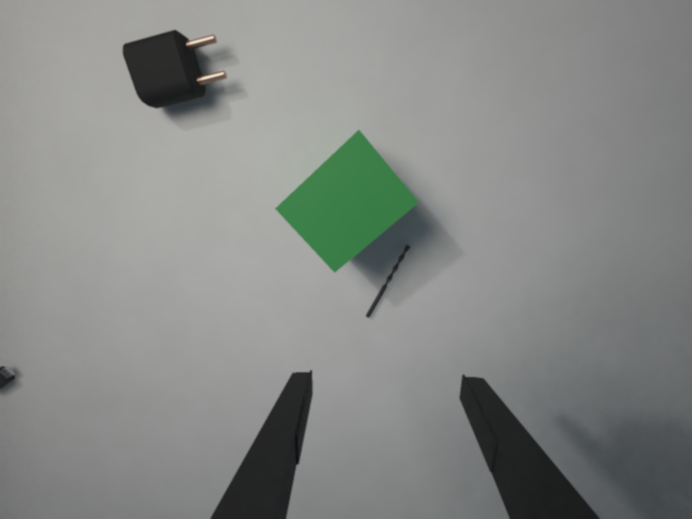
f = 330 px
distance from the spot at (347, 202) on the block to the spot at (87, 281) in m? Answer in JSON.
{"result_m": 0.211}
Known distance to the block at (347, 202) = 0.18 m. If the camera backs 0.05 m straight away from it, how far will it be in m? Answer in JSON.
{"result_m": 0.23}
